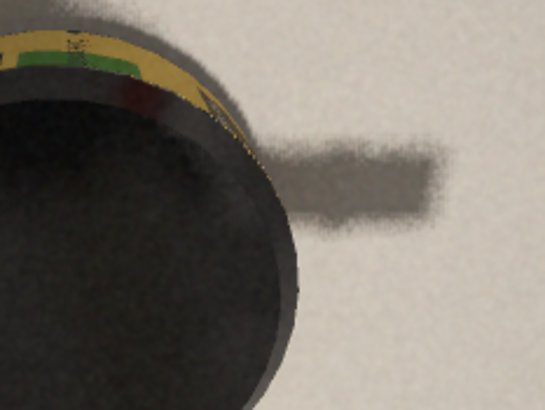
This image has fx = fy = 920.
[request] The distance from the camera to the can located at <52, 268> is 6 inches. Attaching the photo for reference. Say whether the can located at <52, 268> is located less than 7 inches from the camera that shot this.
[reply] Yep.
